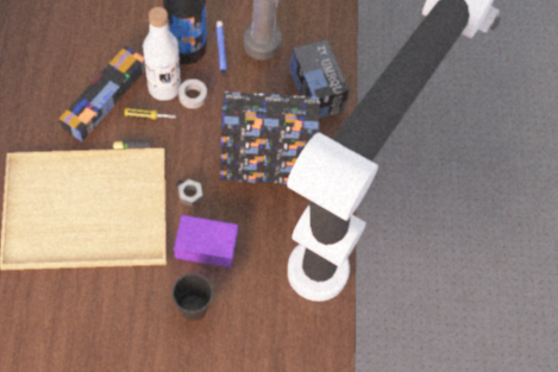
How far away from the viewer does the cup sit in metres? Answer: approx. 1.62 m
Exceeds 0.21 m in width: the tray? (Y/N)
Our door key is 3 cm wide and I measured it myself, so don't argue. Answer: Y
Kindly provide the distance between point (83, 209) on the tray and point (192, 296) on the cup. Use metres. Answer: approx. 0.25 m
